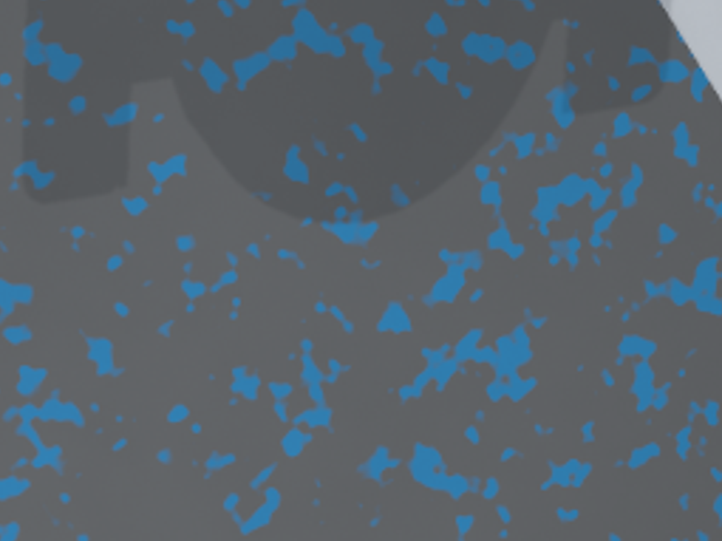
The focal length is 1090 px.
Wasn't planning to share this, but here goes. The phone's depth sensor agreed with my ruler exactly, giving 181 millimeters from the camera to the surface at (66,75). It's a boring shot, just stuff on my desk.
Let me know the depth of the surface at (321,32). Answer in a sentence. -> The surface at (321,32) sits 193 millimeters from the camera.
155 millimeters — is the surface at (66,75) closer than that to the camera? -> nope
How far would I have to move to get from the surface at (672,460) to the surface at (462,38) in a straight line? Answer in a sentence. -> Taking depth into account, the surface at (672,460) and the surface at (462,38) are 89 millimeters apart.
